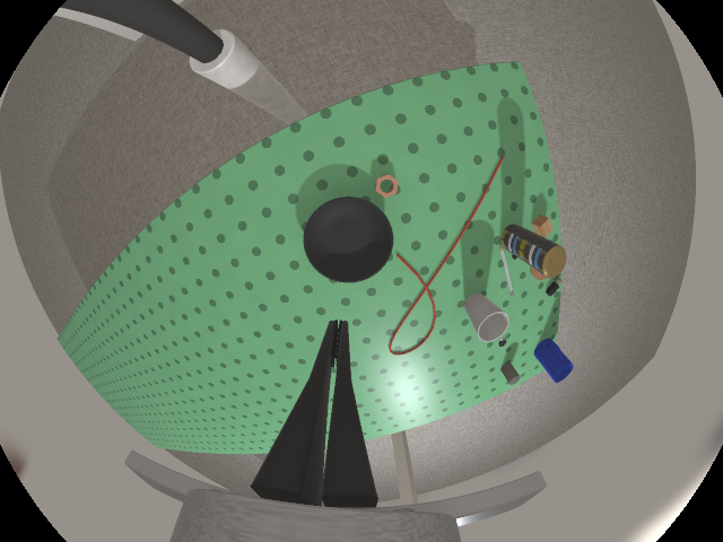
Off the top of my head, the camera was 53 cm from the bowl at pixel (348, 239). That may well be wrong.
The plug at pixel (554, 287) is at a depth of 45 cm.
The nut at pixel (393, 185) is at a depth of 36 cm.
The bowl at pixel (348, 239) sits 40 cm from the camera.
